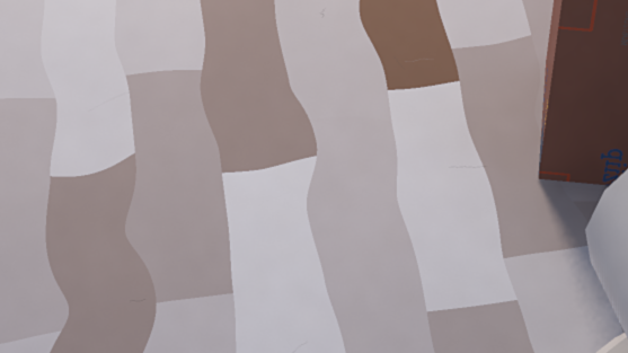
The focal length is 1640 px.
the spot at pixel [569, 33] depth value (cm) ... 61.1
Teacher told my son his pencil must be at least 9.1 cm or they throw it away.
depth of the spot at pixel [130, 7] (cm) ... 74.8
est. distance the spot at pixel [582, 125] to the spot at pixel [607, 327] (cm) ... 8.1
